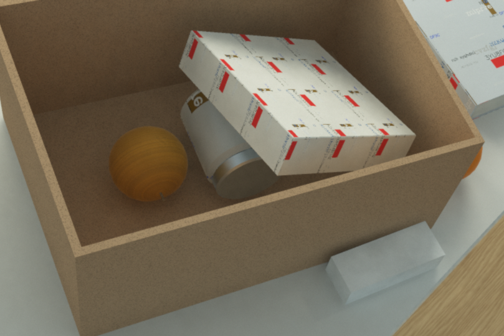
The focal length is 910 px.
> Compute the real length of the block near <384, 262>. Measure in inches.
4.7
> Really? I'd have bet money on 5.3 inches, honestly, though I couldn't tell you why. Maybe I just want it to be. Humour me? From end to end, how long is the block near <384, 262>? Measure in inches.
4.7
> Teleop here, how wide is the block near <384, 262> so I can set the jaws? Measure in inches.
1.9
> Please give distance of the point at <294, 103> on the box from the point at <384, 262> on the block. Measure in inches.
7.5
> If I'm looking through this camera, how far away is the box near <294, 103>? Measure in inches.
33
